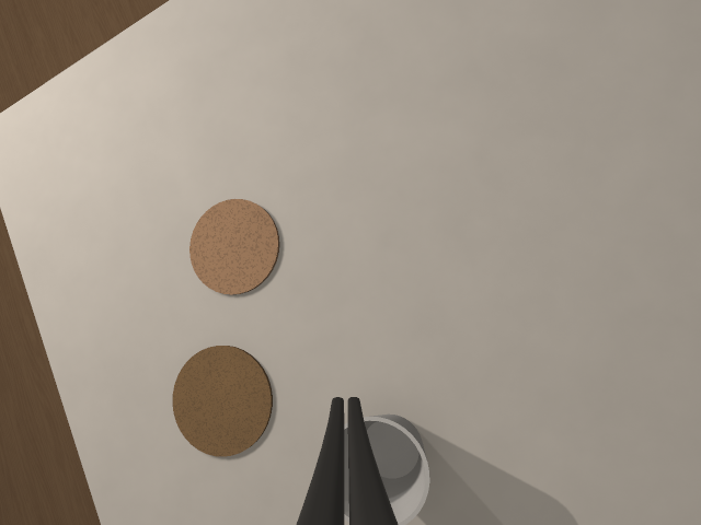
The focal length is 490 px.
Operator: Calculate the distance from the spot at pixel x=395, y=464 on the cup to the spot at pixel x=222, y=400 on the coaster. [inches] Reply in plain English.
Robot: Going straight from the spot at pixel x=395, y=464 on the cup to the spot at pixel x=222, y=400 on the coaster covers 6.6 inches.
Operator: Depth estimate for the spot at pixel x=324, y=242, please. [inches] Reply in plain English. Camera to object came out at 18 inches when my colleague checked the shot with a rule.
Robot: Relative to the camera, the spot at pixel x=324, y=242 sits at a depth of 18 inches.
